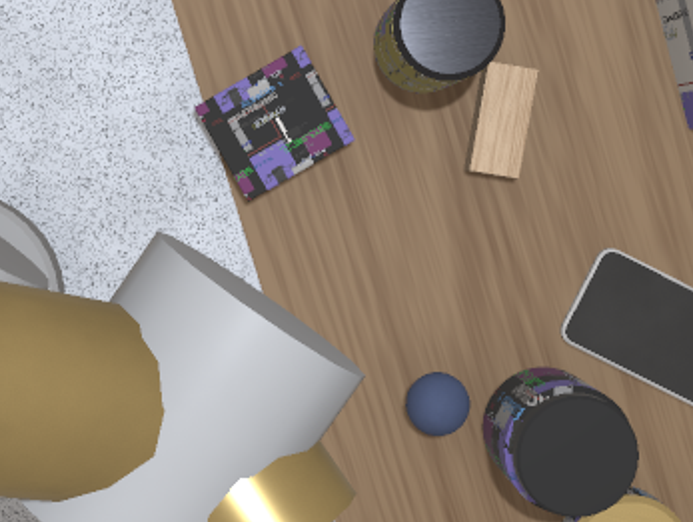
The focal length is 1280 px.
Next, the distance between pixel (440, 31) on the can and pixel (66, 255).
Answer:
roughly 11.8 in
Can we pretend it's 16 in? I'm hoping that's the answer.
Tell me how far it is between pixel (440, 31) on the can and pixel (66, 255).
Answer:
roughly 11.8 in
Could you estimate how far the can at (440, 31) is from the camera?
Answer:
roughly 29.4 in
